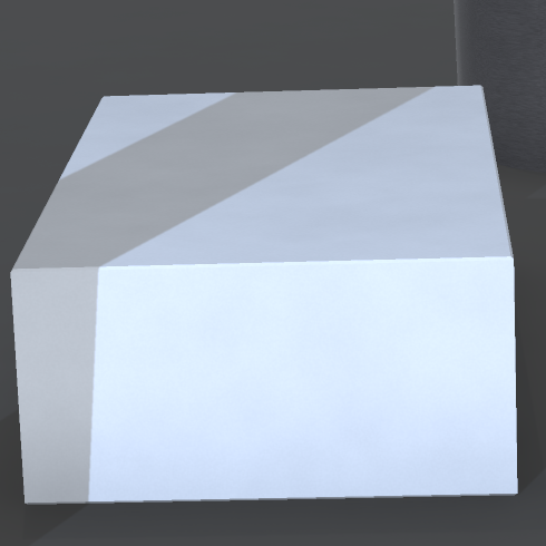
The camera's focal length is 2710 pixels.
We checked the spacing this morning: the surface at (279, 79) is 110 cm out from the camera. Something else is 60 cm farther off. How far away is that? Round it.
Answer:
170 cm
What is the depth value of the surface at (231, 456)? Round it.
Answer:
61 cm
